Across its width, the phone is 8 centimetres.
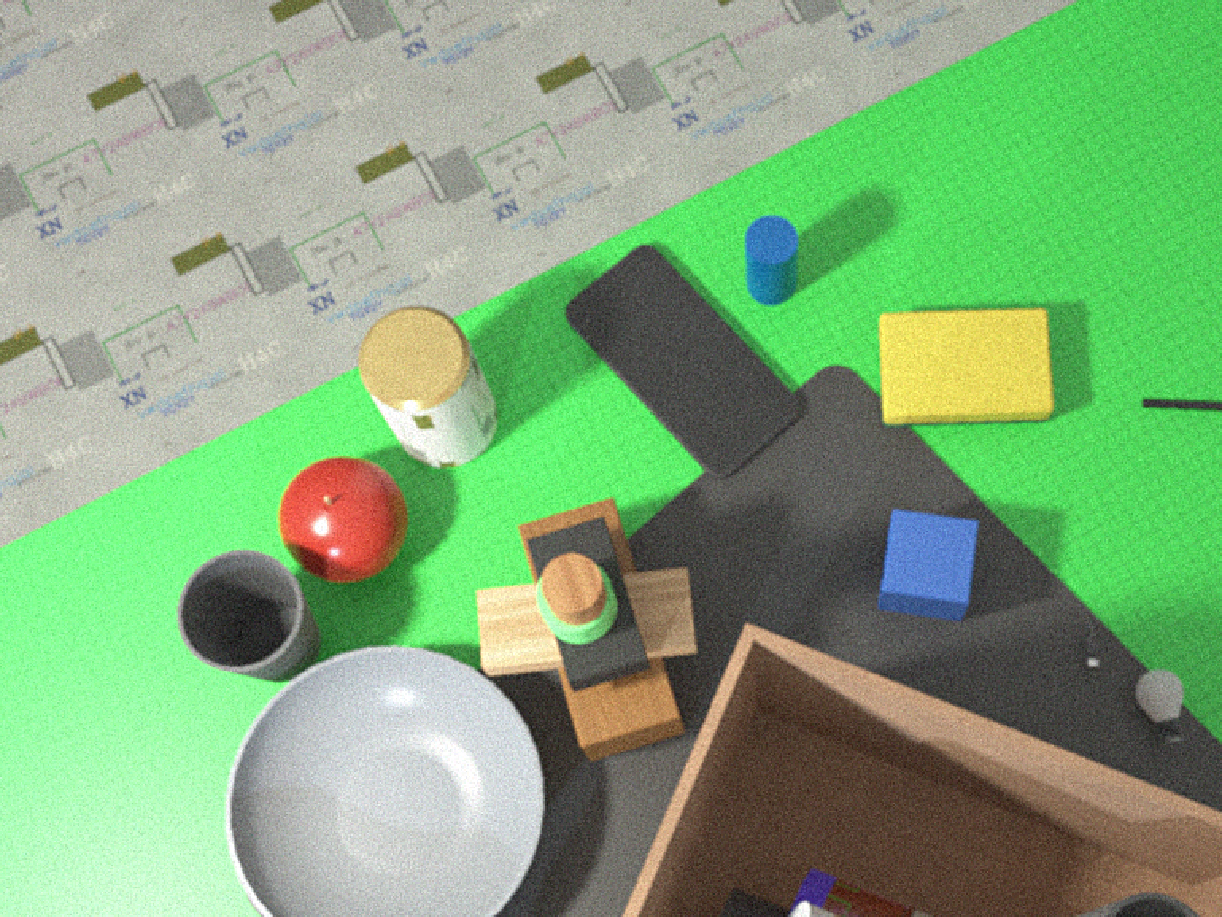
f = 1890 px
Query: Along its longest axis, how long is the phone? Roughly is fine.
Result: 17 centimetres
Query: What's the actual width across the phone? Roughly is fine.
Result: 8 centimetres
